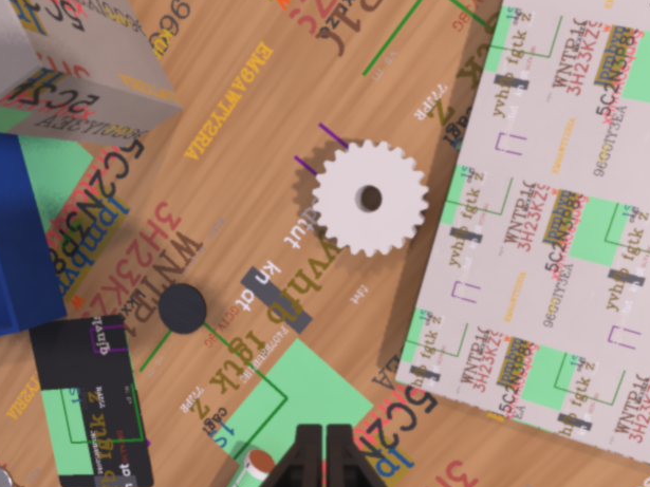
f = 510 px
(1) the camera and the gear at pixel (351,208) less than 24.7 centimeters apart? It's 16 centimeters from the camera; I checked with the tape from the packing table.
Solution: Yes
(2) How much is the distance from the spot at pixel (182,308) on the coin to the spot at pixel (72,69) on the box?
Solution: 9.2 centimeters
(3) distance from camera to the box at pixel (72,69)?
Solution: 13 centimeters
